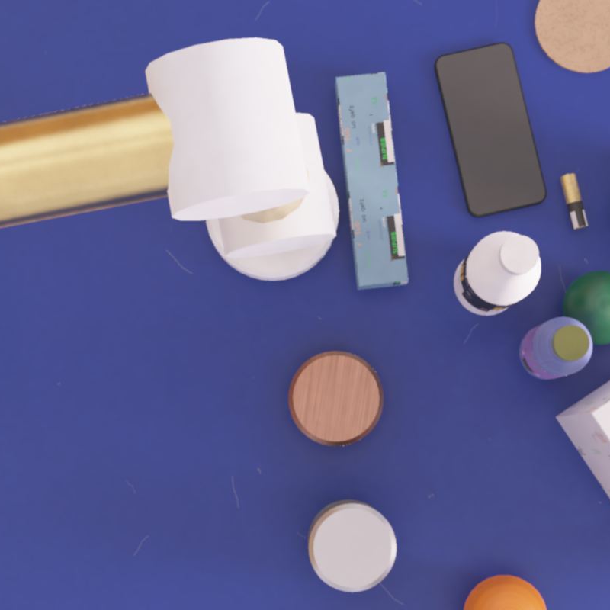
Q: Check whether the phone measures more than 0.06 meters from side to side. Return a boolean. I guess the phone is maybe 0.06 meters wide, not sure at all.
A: True
